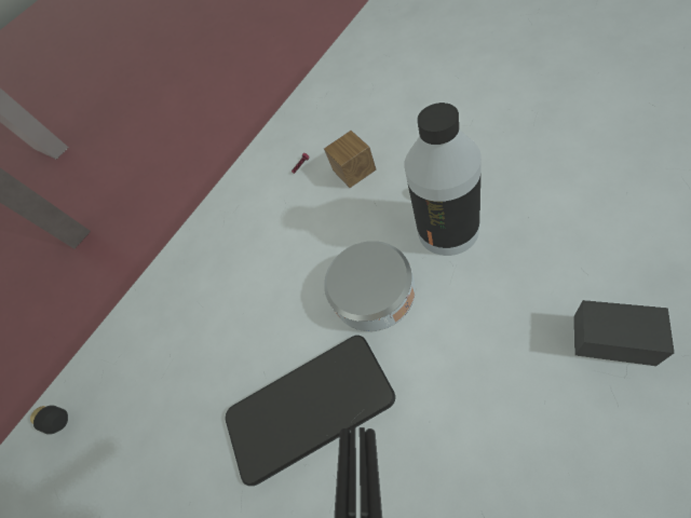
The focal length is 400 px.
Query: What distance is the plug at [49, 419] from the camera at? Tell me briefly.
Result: The depth at the plug at [49, 419] is 40.6 centimetres.
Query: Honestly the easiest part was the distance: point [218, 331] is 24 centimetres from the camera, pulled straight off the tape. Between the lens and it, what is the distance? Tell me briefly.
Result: Point [218, 331] has a depth from the camera of 24 centimetres.
